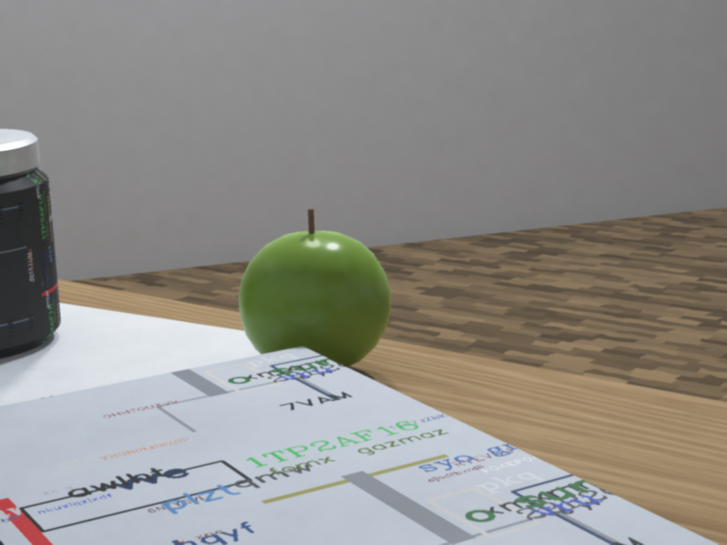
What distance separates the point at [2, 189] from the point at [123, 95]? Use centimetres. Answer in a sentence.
The direct distance between the point at [2, 189] and the point at [123, 95] works out to 280.6 cm.

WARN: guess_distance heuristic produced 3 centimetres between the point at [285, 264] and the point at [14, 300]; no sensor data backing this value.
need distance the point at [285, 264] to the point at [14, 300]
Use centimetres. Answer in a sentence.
In the real scene, the point at [285, 264] and the point at [14, 300] are separated by 13.6 cm, point to point.

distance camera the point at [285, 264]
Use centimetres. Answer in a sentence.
The camera is separated from the point at [285, 264] by 57.2 cm.

